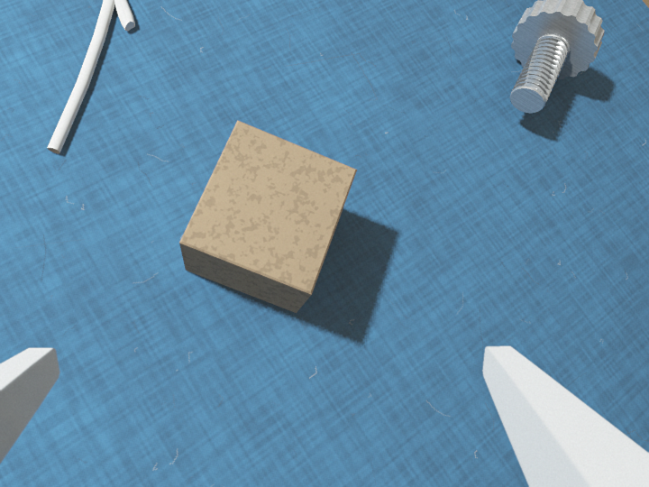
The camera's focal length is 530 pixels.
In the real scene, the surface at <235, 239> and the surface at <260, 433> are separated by 90mm, point to point.
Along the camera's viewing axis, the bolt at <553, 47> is 295mm out.
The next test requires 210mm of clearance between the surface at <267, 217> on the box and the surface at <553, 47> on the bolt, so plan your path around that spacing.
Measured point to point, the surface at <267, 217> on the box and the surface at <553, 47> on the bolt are 194mm apart.
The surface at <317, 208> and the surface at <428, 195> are 89mm apart.
